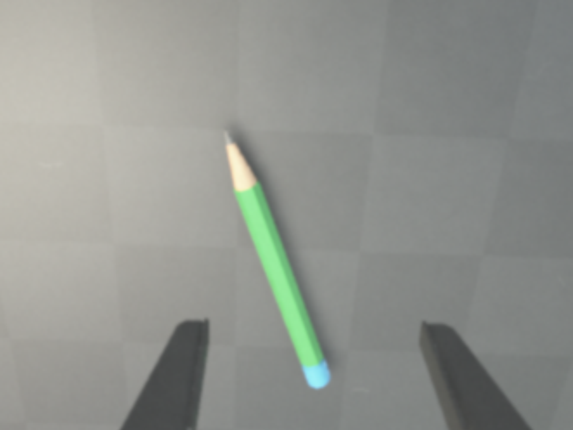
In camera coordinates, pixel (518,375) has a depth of 21cm.
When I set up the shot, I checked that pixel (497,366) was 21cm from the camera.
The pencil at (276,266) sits 18.1cm from the camera.
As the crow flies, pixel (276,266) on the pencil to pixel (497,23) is 9.2cm.
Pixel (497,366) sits 21cm from the camera.
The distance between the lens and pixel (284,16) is 15.5cm.
